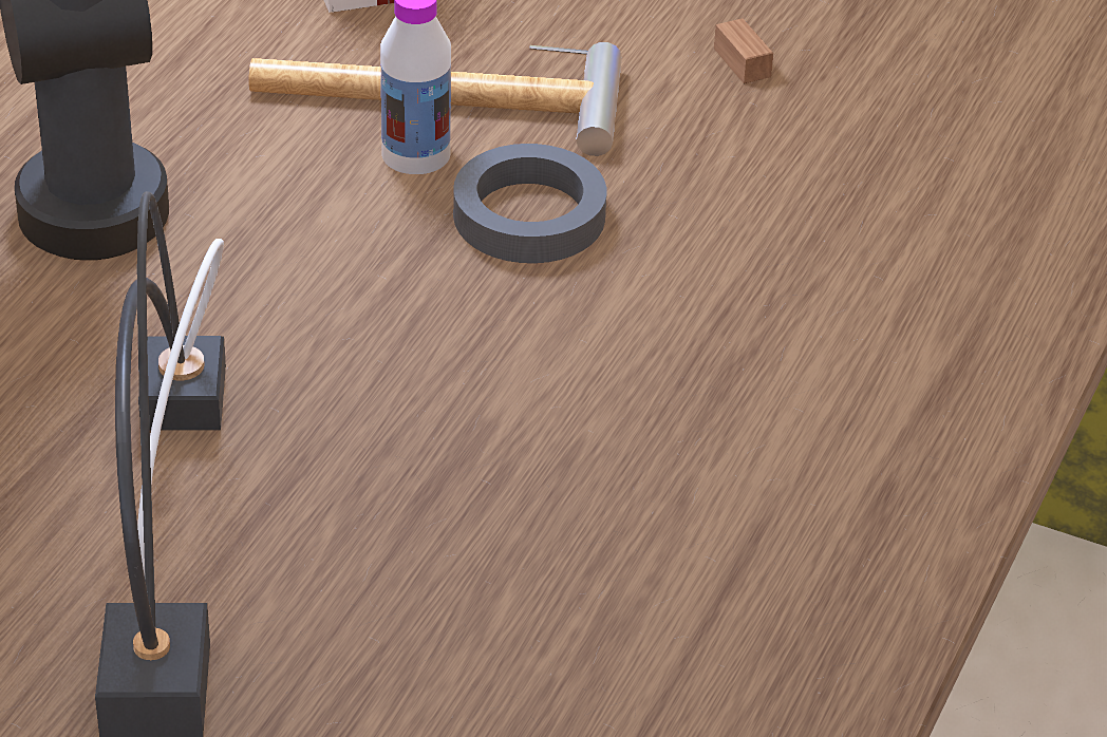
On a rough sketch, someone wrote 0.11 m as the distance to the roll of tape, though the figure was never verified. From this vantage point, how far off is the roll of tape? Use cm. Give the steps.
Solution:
Actual size: about 10.8 cm
Edge pixels: (453, 203), (605, 203)
Size in the image = 605 - 453 = 152 px
Focal length: about 2760 px
Depth = focal length * actual size / size in the image = 2760 * 10.8 / 152 = 196.1 cm
